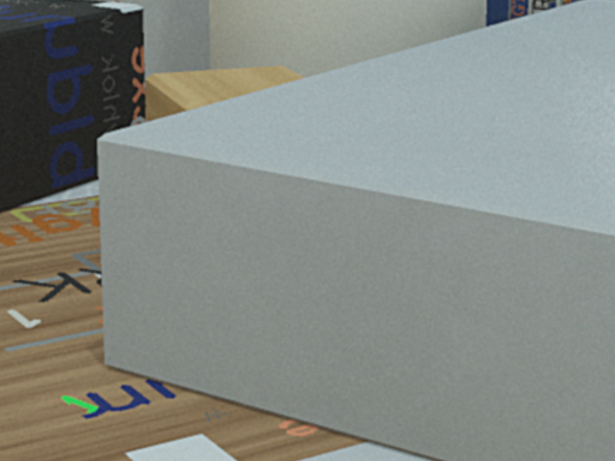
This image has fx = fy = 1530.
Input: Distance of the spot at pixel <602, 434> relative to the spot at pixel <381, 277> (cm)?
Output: 3.3 centimeters
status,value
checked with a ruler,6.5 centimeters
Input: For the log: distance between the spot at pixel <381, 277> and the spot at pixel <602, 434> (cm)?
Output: 6.5 centimeters
